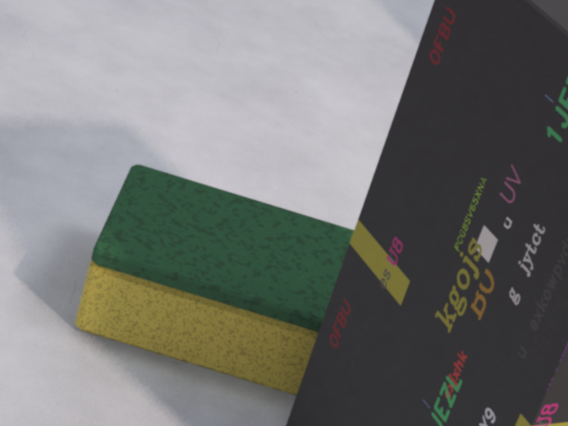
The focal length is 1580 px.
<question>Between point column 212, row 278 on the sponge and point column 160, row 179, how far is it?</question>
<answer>Roughly 6.3cm.</answer>
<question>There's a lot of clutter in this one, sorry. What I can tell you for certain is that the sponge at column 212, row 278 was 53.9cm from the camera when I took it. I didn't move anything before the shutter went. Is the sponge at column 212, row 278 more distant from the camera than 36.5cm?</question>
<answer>Yes.</answer>
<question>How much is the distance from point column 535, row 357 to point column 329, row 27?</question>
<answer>Roughly 45cm.</answer>
